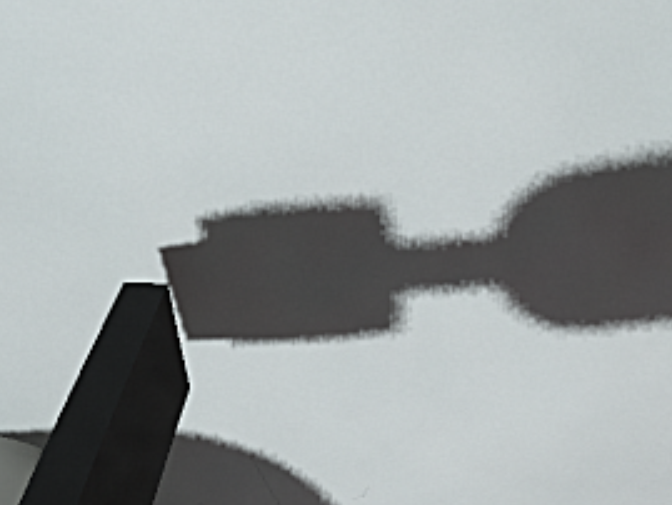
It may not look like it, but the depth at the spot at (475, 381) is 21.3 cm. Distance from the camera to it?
21.3 cm.

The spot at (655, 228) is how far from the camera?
Roughly 18.5 cm.

